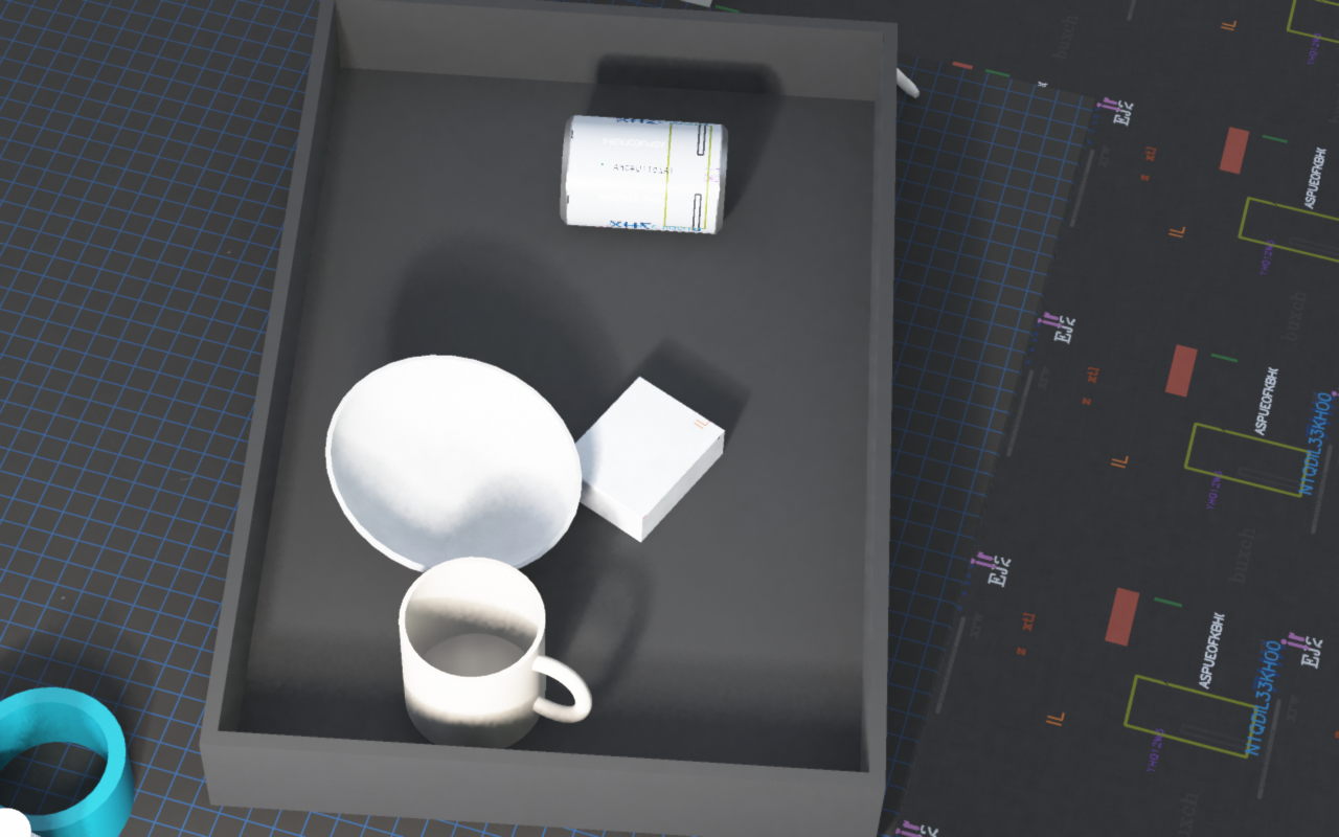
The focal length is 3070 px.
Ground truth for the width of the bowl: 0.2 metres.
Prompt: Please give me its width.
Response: 0.2 metres

